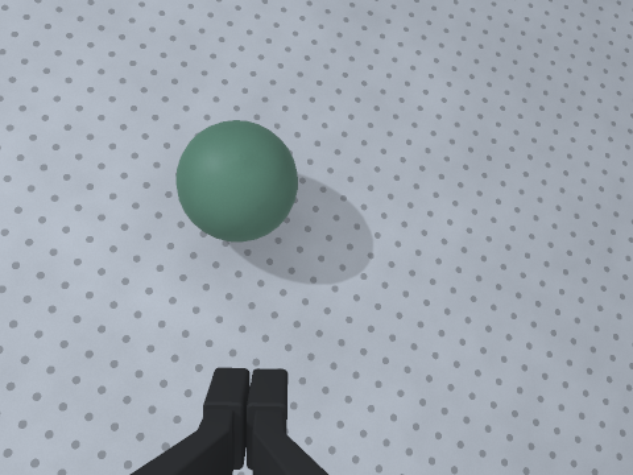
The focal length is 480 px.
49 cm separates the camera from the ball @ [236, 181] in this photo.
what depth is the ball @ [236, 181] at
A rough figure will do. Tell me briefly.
The camera is 49 cm from the ball @ [236, 181].
